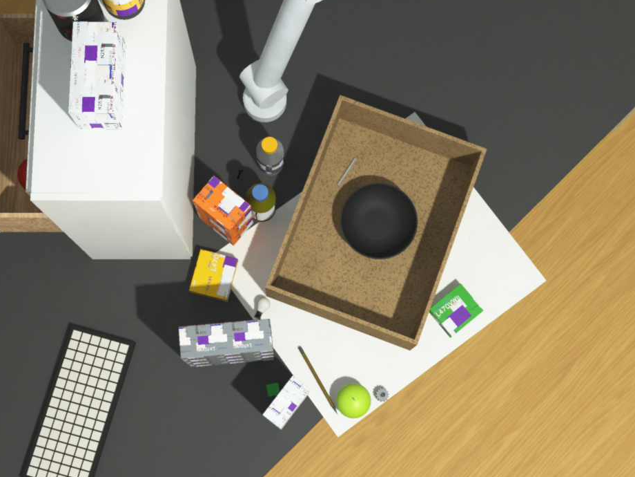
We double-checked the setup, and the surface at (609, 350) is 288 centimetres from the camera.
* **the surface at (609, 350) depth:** 288 centimetres
